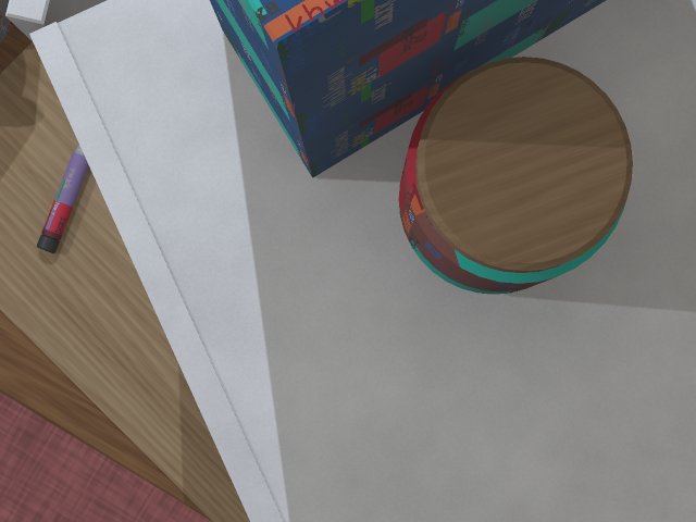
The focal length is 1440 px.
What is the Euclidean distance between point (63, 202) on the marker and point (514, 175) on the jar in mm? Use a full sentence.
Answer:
The direct distance between point (63, 202) on the marker and point (514, 175) on the jar works out to 587 mm.
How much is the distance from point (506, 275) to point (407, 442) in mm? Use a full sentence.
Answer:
From point (506, 275) to point (407, 442) it is 103 mm.
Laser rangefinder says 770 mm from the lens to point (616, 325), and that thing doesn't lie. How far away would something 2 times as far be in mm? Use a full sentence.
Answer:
That comes to 1540 mm.
